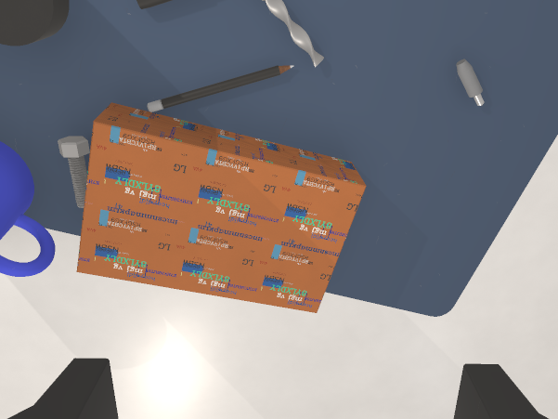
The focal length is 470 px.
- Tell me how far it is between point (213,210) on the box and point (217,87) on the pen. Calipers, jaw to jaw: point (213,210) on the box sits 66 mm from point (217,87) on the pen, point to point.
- According to the information above, 66 mm.
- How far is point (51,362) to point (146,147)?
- I get 198 mm.
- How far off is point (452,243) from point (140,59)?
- Straight line: 227 mm.
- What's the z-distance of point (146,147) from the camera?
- The depth is 230 mm.
